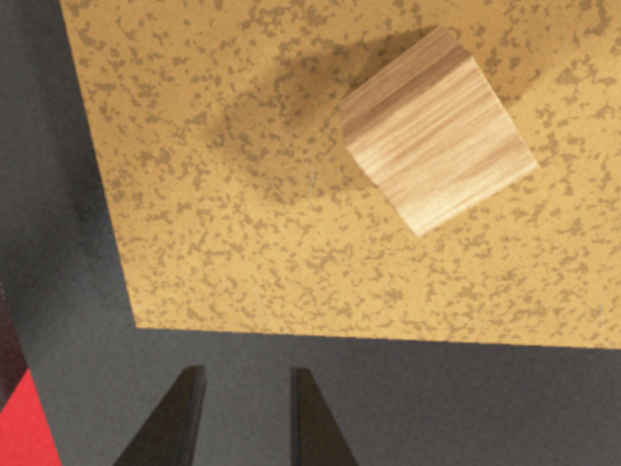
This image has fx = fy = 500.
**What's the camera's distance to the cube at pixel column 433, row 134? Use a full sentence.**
Seen from the camera, the cube at pixel column 433, row 134 lies at a depth of 146 mm.

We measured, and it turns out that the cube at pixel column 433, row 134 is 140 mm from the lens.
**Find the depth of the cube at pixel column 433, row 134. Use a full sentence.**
Along the camera's viewing axis, the cube at pixel column 433, row 134 is 140 mm out.

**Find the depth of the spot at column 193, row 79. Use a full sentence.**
The spot at column 193, row 79 has a depth from the camera of 171 mm.

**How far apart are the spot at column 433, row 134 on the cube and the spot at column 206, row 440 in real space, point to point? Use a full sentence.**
The vector from the spot at column 433, row 134 on the cube to the spot at column 206, row 440 has a length of 263 mm.

